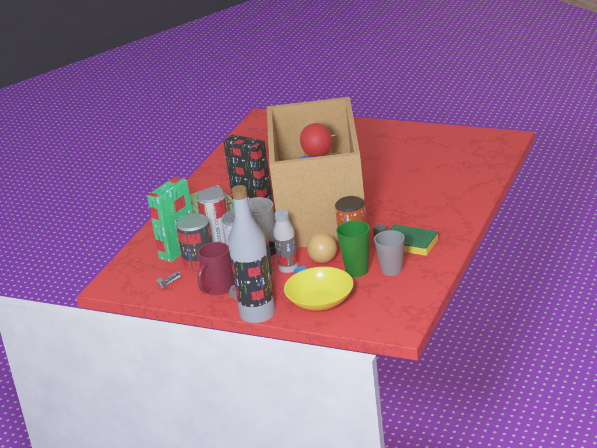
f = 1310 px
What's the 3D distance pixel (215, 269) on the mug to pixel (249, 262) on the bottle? approx. 0.6 feet
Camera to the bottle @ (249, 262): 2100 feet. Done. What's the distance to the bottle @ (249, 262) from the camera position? It looks closer to 8.7 feet, so I'd double-check that 2100 feet.
